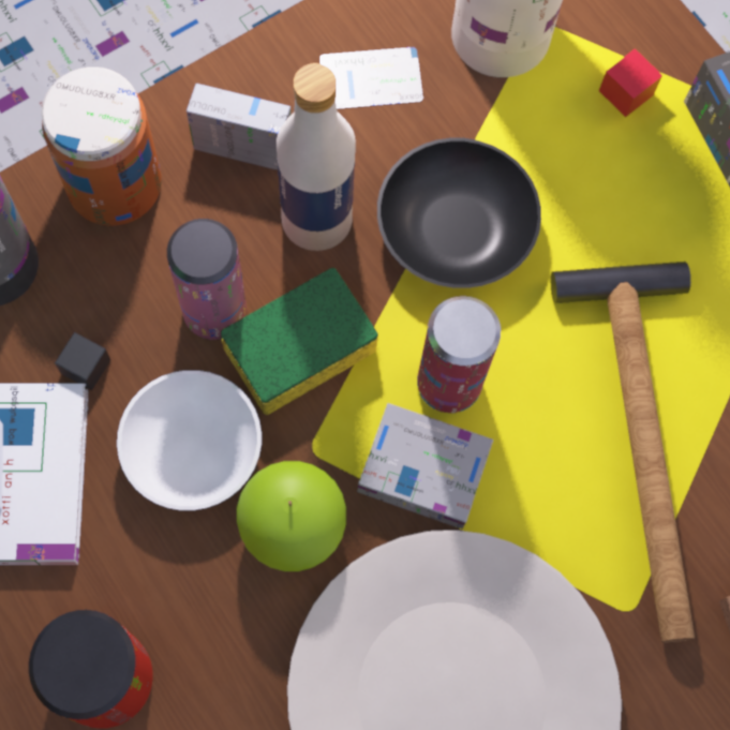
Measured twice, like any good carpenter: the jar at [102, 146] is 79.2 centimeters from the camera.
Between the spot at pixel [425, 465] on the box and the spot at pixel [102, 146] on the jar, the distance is 26.6 centimeters.
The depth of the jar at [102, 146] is 79.2 centimeters.
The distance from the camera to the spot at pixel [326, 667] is 79.7 centimeters.
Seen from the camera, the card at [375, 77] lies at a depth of 92.6 centimeters.
